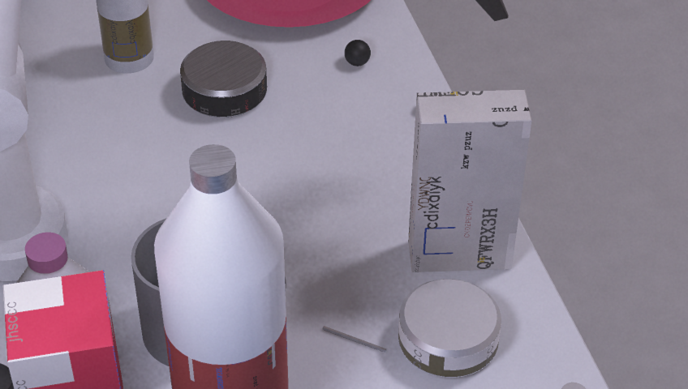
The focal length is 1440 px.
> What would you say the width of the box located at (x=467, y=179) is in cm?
9.2 centimeters
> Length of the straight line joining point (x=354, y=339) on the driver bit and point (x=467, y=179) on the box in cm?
16.6 centimeters
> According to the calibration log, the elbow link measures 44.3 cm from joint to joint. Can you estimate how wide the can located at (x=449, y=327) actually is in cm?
8.4 centimeters
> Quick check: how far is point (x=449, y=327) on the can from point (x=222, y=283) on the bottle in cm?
29.4 centimeters
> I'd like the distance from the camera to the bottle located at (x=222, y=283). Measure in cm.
94.7 centimeters
